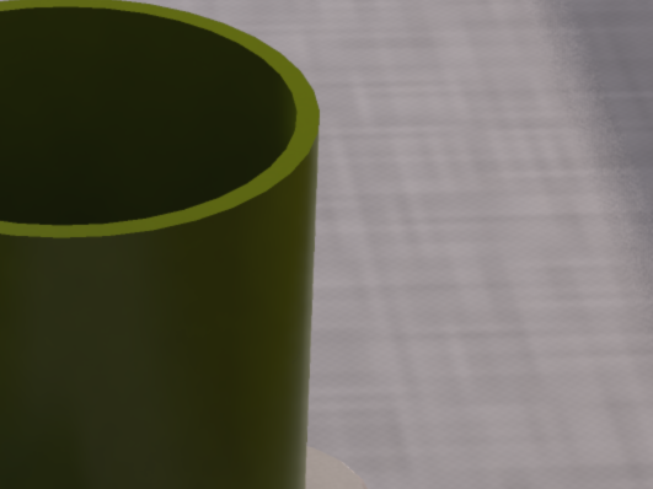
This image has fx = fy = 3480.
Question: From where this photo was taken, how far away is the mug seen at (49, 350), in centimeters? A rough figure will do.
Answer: 43

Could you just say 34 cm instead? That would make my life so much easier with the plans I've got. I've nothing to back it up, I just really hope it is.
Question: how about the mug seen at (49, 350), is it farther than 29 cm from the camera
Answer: yes

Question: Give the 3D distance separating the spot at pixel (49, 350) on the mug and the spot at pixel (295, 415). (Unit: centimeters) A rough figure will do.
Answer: 4

